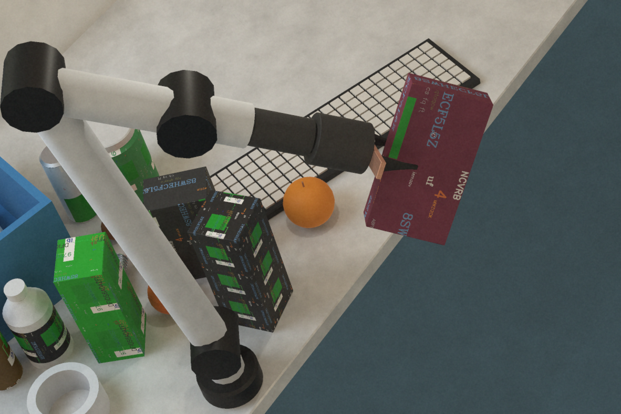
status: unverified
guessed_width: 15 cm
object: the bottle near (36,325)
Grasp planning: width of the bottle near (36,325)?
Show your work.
Distance ≈ 192.4 cm
Opposite edges: (13, 335), (56, 310)
Size in the image = √((56 - 13)² + (335 - 310)²) = 50 px
Focal length ≈ 1410 px
Physical size = distance · size in the image / focal length = 192.4 · 50 / 1410 = 6.8 cm
